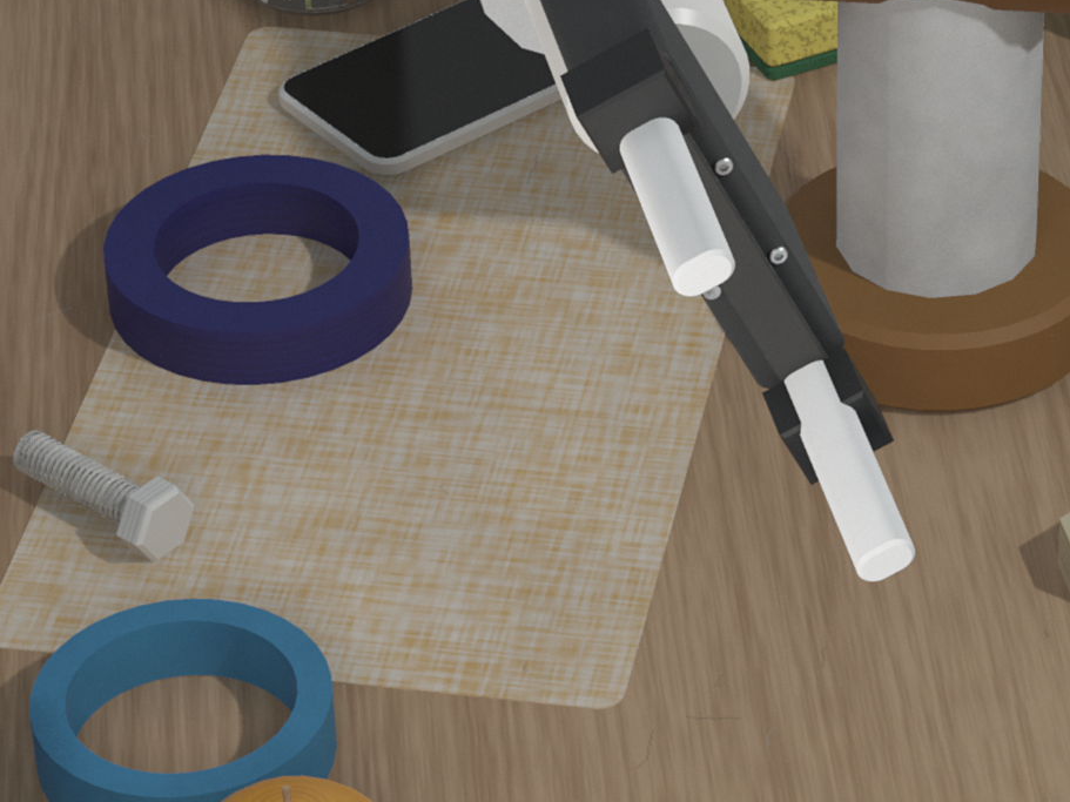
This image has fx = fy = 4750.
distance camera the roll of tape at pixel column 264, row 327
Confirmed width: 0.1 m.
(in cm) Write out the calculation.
Actual size = 10.0 cm (as stated)
Edge pixels: (106, 282), (410, 257)
Size in the image = sqrt((410 - 106)**2 + (282 - 257)**2) = 305 px
Depth = focal length * actual size / size in the image = 4750 * 10.0 / 305 = 155.7 cm
